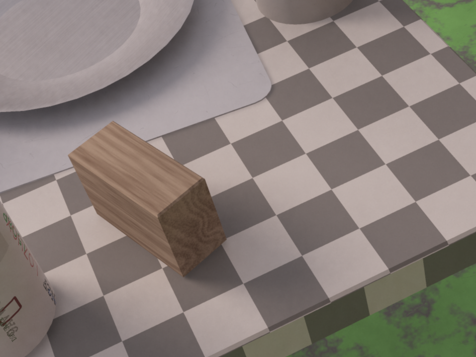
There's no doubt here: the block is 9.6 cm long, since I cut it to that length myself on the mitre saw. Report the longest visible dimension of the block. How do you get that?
Actual size ≈ 9.6 cm (given)
So the length is 9.6 cm.
